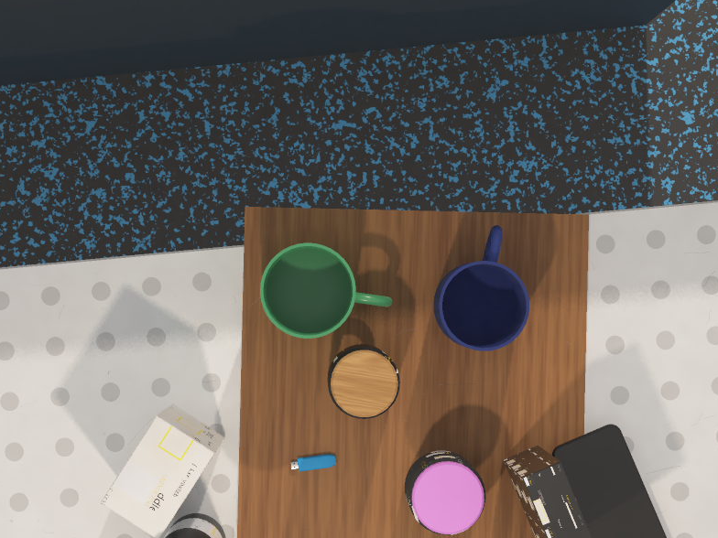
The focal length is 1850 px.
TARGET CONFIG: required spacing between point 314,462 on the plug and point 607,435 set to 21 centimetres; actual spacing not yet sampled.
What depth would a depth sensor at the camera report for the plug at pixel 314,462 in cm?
183 centimetres
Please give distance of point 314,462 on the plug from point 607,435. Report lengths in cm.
29 centimetres
